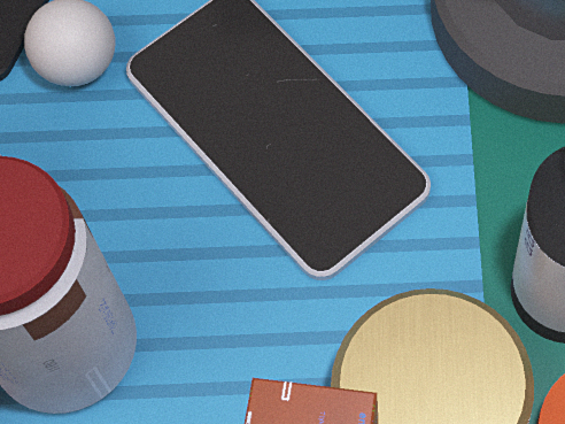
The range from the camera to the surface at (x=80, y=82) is 0.656 metres.
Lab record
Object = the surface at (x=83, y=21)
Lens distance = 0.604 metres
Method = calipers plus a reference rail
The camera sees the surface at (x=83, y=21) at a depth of 0.604 metres.
